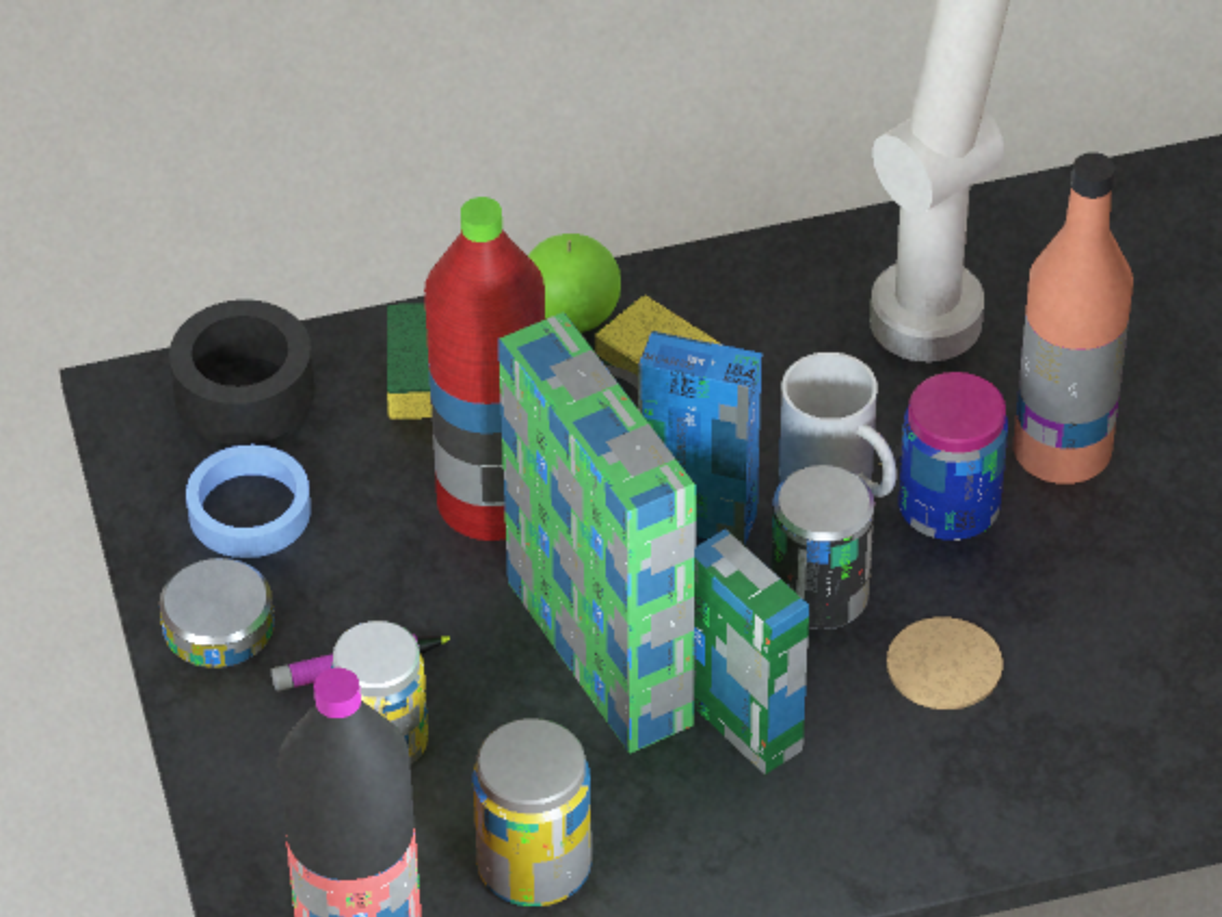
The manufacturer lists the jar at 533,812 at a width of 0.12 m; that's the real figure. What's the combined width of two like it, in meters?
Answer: It works out to 0.24 m.
